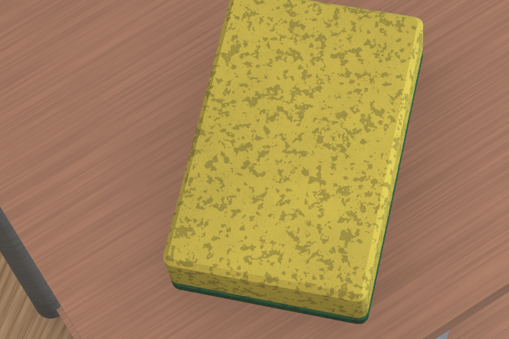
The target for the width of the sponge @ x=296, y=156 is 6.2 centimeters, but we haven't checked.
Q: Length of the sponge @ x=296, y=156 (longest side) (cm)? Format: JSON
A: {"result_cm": 11.2}
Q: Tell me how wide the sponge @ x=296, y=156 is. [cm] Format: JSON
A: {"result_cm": 7.3}
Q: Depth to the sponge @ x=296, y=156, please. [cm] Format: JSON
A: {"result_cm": 59.7}
